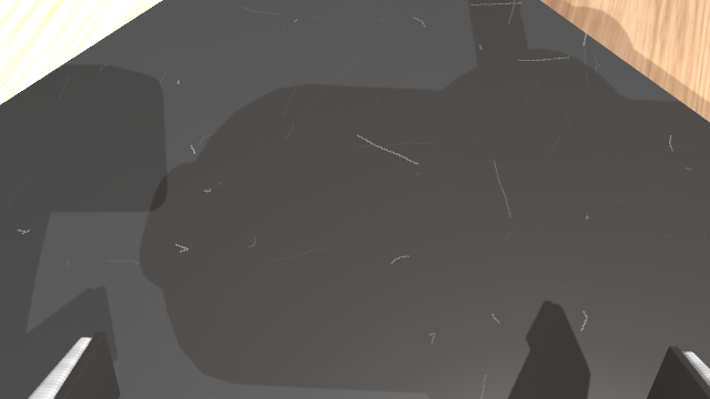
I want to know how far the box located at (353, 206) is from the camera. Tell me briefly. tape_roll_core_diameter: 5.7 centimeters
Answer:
Roughly 14 centimeters.
